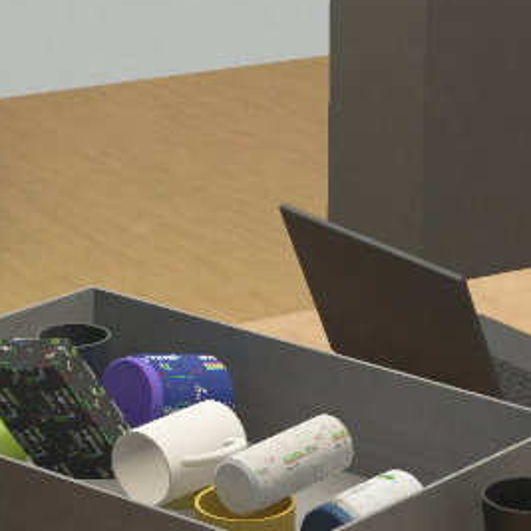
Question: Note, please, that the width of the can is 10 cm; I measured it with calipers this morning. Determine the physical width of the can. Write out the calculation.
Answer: True size ≈ 10.0 cm (given)
There's nothing to calculate: the width is 10.0 cm.
